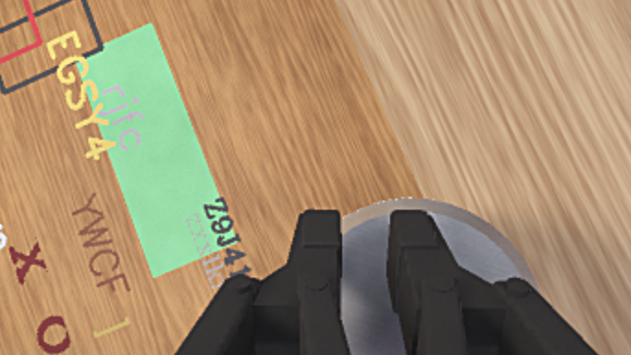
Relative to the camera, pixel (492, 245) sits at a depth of 147 mm.
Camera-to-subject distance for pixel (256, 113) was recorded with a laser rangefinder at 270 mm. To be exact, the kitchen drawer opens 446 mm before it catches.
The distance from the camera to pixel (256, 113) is 270 mm.
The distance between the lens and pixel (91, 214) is 273 mm.
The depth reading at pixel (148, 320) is 264 mm.
